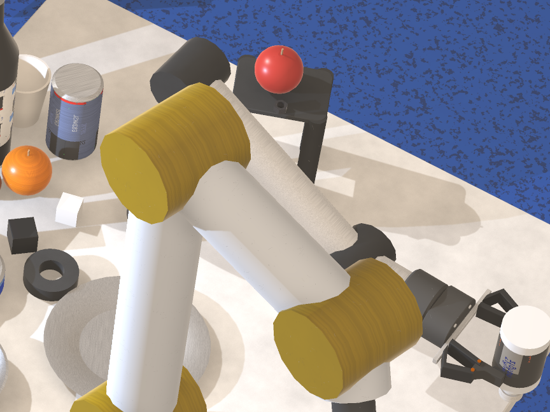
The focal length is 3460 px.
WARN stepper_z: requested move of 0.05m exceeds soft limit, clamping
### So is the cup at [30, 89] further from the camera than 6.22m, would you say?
no

